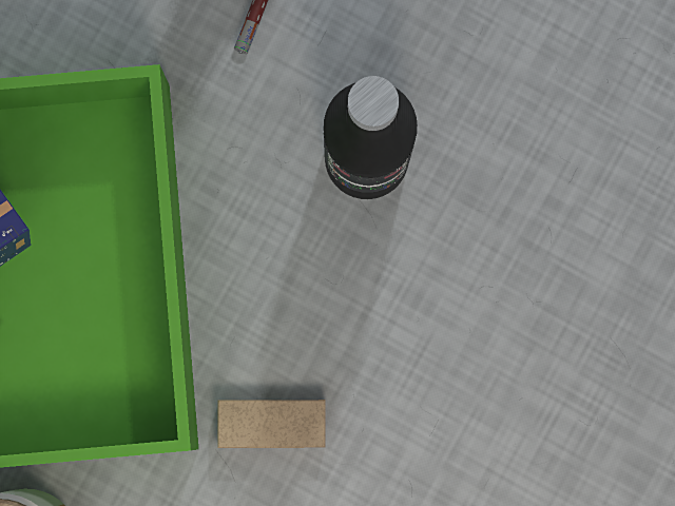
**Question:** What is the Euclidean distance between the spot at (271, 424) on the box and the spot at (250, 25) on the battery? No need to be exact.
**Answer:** Roughly 28 cm

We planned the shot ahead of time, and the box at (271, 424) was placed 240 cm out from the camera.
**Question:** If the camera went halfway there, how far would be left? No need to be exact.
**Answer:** 120 cm

